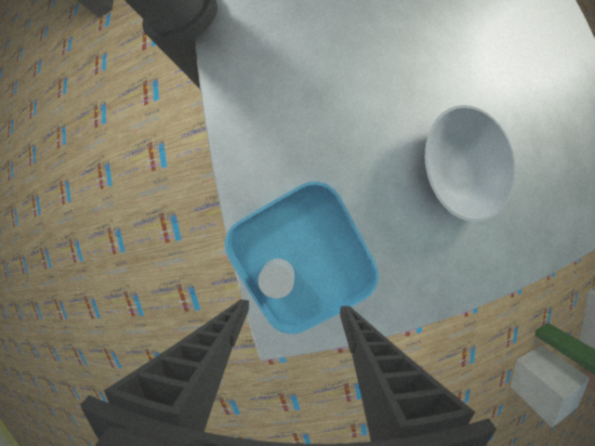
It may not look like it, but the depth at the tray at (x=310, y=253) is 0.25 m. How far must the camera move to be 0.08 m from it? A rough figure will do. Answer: It works out to 0.17 m.
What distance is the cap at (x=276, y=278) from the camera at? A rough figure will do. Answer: Depth: 0.23 m.
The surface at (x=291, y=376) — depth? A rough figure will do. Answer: The depth is 0.99 m.
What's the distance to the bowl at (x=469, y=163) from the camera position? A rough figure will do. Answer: 0.24 m.
